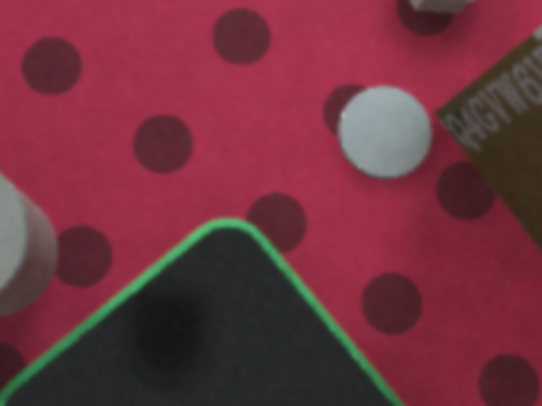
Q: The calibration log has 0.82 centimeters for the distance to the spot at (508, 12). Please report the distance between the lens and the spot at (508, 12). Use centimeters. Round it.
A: I think there's been a mix-up: it looks like 22 centimeters, not 0.82 centimeters.
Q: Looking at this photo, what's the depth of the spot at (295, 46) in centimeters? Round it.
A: 21 centimeters
